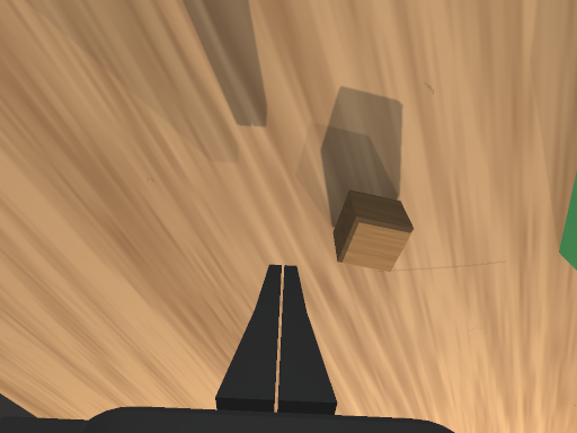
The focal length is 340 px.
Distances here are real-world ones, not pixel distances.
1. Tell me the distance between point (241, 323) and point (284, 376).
About 0.111 m.
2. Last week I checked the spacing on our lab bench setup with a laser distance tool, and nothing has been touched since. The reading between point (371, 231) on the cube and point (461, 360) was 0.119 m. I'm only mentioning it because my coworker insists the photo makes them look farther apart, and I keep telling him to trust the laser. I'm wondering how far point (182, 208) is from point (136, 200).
Straight line: 0.017 m.
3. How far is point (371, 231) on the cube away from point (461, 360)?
Straight line: 0.119 m.
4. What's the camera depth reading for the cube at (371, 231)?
0.111 m from the camera.
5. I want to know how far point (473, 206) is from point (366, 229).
It comes to 0.048 m.
